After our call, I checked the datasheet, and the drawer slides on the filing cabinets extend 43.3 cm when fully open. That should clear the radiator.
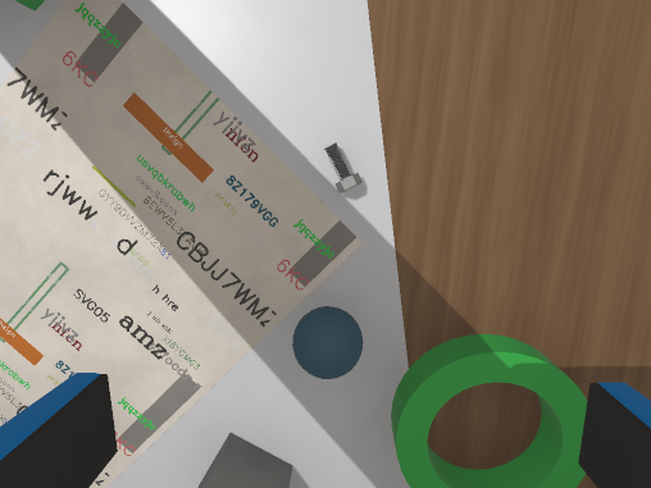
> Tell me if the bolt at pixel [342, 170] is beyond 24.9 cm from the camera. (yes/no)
no
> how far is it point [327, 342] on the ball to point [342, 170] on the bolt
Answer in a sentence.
Taking depth into account, point [327, 342] on the ball and point [342, 170] on the bolt are 9.2 cm apart.
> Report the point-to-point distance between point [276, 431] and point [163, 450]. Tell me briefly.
Straight-line distance, point [276, 431] to point [163, 450]: 7.9 cm.
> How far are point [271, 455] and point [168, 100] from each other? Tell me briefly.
The Euclidean distance from point [271, 455] to point [168, 100] measures 23 cm.
